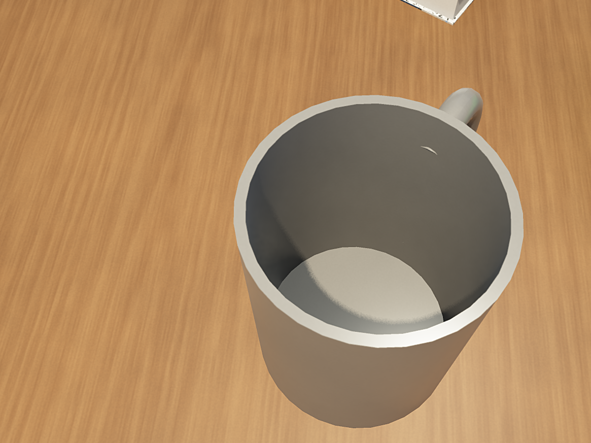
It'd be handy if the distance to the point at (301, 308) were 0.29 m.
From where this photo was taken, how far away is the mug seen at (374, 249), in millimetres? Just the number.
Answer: 255
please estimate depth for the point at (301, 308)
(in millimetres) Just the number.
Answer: 244
